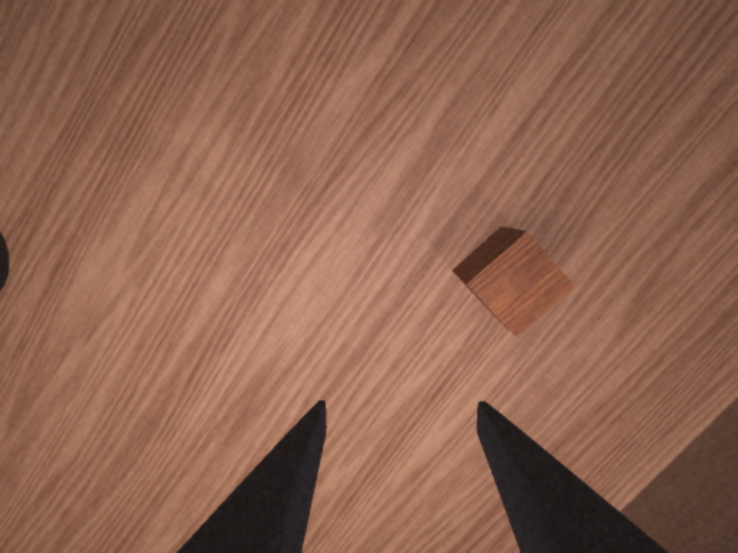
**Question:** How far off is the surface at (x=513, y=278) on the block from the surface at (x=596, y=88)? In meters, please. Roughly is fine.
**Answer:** 0.15 m

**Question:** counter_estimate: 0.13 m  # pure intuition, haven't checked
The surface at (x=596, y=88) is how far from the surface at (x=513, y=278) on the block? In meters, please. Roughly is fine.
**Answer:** 0.15 m

